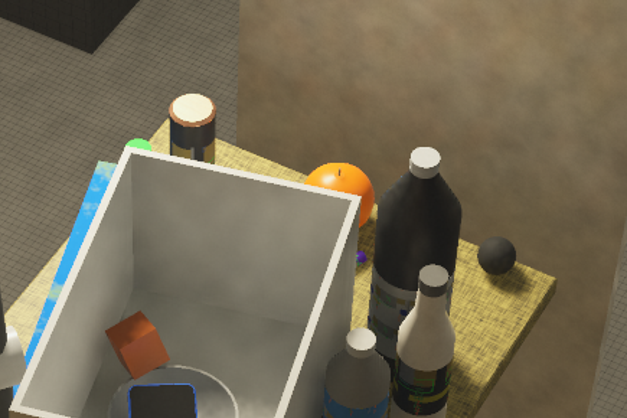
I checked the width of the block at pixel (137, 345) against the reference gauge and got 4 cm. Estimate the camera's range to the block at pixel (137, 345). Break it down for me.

True span ≈ 4.0 cm (from the question)
Edge pixels: (117, 356), (157, 334)
Span in the image = sqrt((157 - 117)^2 + (356 - 334)^2) = 46 px
Focal length ≈ 2520 px
Distance from the camera = focal length * true span / span in the image = 2520 * 4.0 / 46 = 219.1 cm
